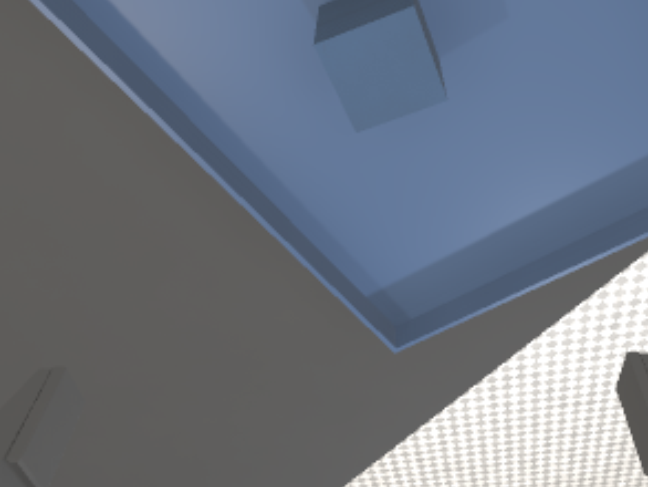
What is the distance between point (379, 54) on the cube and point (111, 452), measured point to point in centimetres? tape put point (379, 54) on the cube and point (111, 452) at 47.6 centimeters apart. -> Using the given value, 47.6 centimeters.
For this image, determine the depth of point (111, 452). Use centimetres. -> That's 61 centimeters.
